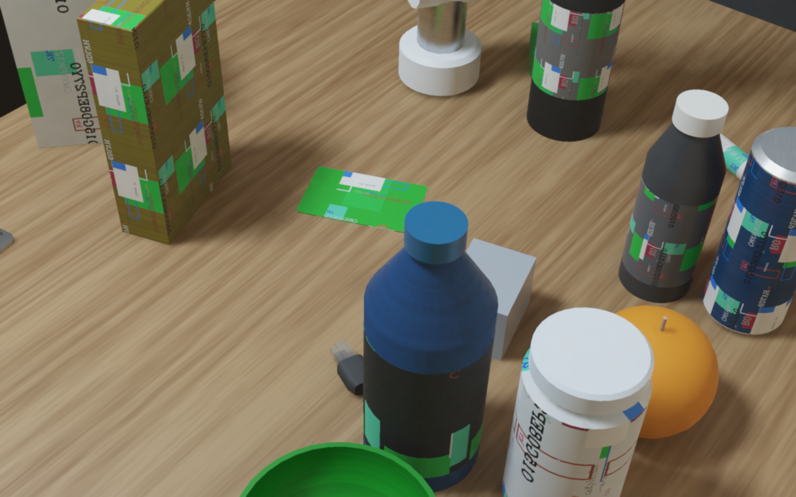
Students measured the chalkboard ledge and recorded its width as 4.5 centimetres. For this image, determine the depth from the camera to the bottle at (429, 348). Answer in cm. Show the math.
True size ≈ 6.5 cm
Opposite edges: (363, 337), (491, 353)
Apparent size = √((491 − 363)² + (353 − 337)²) = 129 px
Focal length ≈ 1030 px
Distance = focal length × true size / apparent size = 1030 × 6.5 / 129 = 51.9 cm
